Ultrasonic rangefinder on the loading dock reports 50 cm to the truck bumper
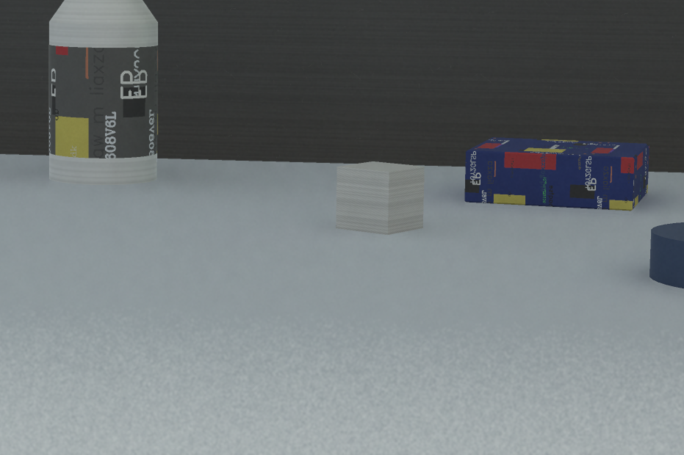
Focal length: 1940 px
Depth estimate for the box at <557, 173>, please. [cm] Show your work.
True span ≈ 9.8 cm
Opposite edges: (465, 170), (647, 177)
Span in the image = √((647 − 465)² + (177 − 170)²) = 182 px
Depth = focal length × true span / span in the image = 1940 × 9.8 / 182 = 104.5 cm
